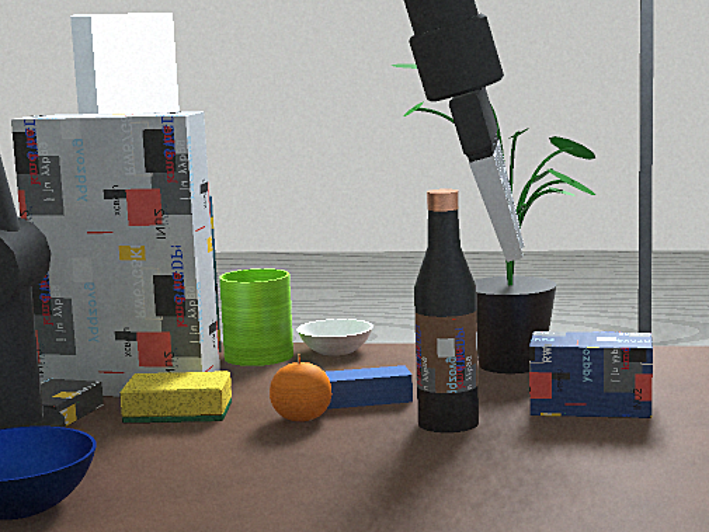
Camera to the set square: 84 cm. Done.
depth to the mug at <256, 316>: 153 cm
